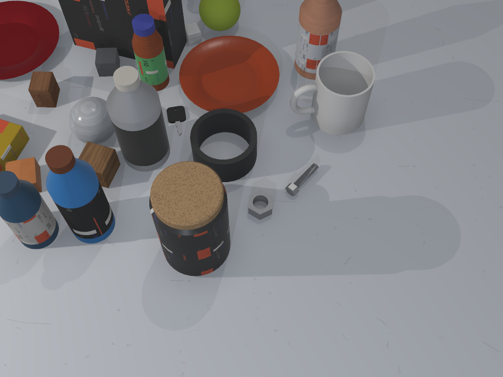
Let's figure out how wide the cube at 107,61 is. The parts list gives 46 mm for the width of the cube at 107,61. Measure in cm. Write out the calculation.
Physical size = 4.6 cm (given)
Answer: 4.6 cm
